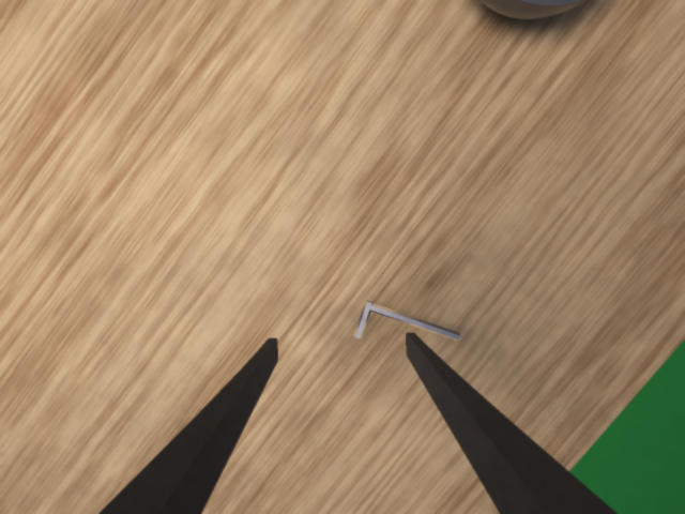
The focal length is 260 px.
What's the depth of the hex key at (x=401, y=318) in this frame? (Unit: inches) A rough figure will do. about 7 in
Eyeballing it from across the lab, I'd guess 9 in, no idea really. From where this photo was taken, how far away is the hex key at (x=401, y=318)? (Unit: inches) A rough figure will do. about 7 in
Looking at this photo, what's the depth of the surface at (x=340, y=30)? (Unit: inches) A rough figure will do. about 7 in
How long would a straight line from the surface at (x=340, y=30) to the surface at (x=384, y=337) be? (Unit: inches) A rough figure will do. about 8 in
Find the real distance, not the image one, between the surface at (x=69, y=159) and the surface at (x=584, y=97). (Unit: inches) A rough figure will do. about 14 in
